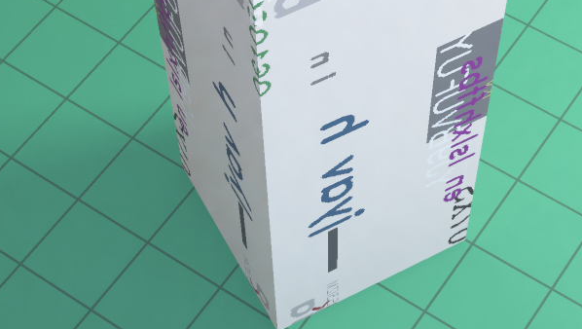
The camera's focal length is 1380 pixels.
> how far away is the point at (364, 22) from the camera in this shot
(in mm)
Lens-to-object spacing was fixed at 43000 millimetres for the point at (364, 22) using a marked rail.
That 43000 millimetres doesn't fit this picture. I'd estimate 313 millimetres.
